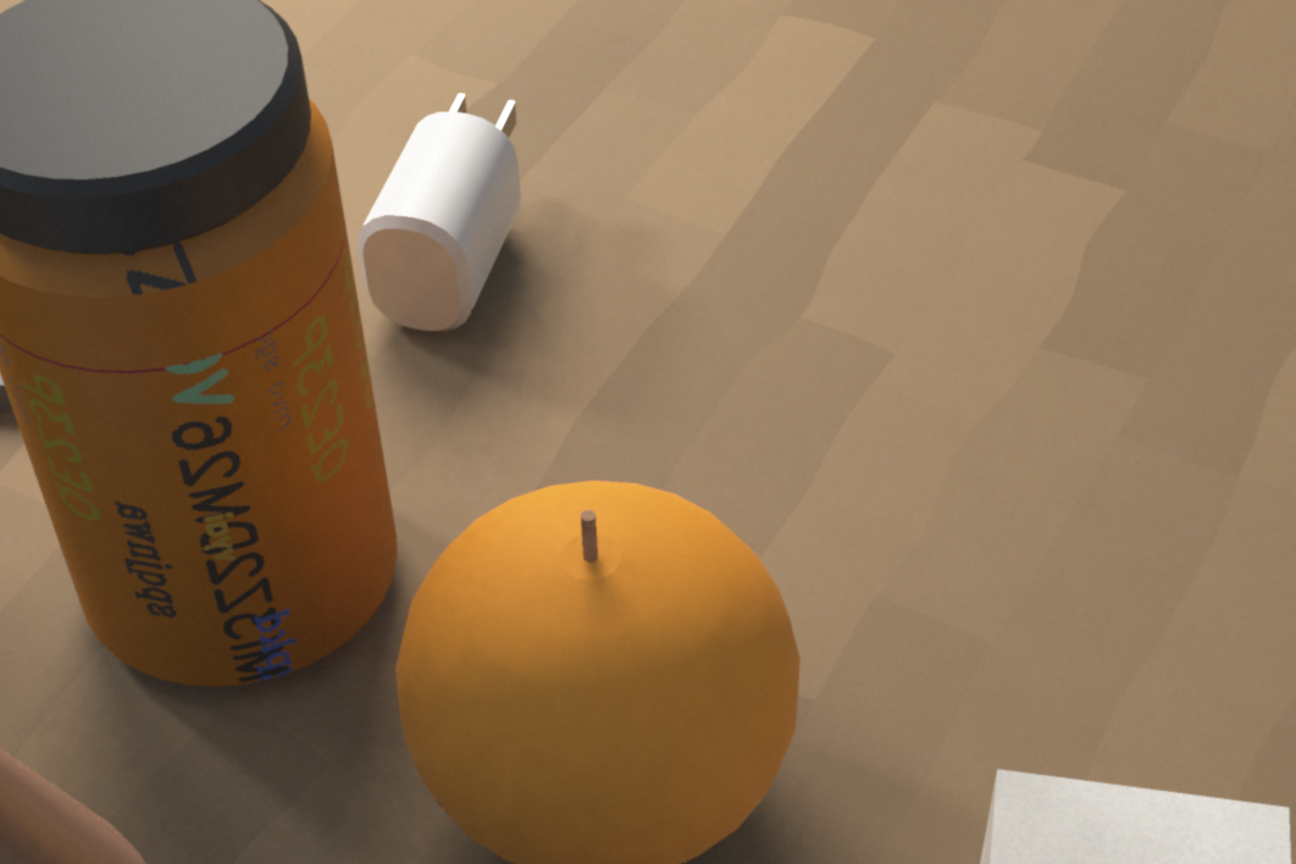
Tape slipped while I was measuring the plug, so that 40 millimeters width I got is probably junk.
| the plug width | 32 millimeters |
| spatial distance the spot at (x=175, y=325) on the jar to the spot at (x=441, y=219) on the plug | 131 millimeters |
